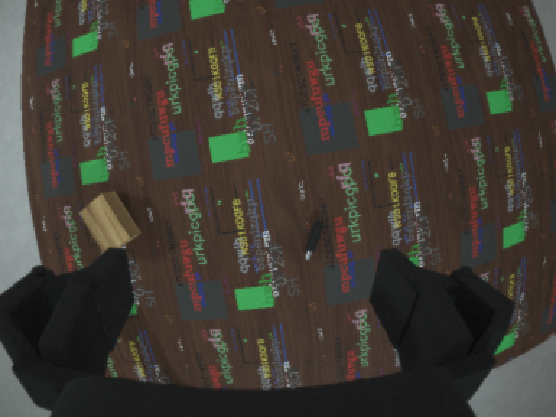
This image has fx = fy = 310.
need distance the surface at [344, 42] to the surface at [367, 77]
That's roughly 4.9 centimetres.
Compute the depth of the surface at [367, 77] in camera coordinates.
That's 32.3 centimetres.
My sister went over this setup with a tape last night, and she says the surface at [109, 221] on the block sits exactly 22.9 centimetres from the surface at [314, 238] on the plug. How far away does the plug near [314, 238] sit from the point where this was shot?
The camera is 33.5 centimetres from the plug near [314, 238].
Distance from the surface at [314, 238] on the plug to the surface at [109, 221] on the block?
Using the given value, 22.9 centimetres.
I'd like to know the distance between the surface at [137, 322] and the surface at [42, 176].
Straight line: 23.9 centimetres.
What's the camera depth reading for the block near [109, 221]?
31.6 centimetres from the camera.
